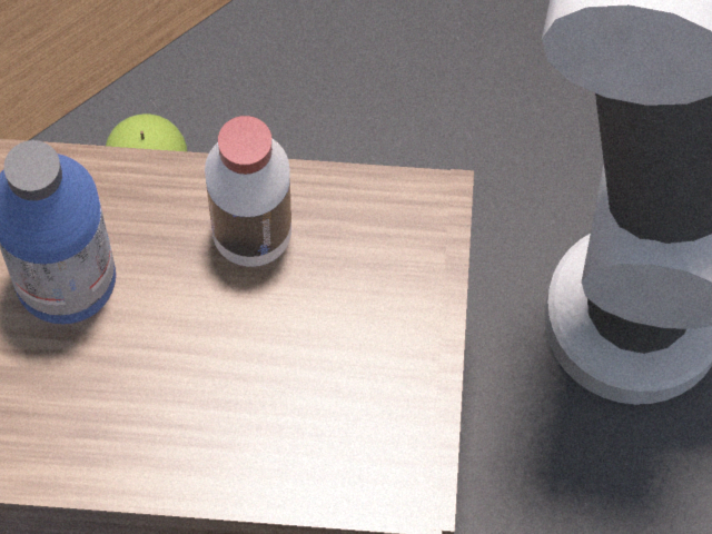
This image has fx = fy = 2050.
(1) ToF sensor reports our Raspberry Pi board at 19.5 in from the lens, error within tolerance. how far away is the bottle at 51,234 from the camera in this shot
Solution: ~44.2 in
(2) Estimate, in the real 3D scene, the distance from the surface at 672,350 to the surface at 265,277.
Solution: ~13.2 in
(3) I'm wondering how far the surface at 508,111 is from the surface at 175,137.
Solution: ~10 in
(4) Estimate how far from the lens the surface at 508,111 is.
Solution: ~60.5 in
